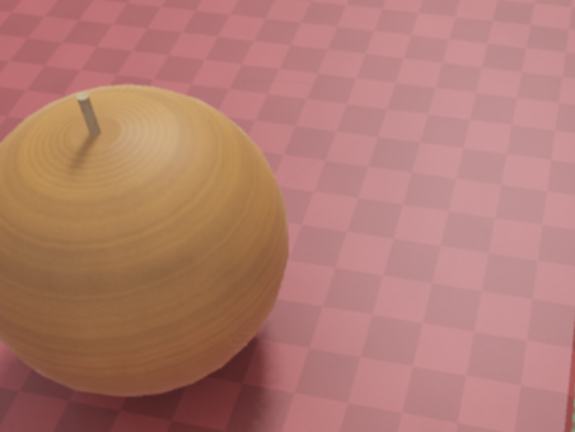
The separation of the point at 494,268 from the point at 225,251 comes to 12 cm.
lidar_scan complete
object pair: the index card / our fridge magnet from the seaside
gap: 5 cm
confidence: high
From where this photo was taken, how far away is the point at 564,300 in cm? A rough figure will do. ~31 cm.
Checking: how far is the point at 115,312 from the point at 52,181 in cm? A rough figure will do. ~4 cm.
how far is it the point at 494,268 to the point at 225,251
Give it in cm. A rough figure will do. 12 cm.
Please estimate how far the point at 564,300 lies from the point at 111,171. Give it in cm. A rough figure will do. ~17 cm.
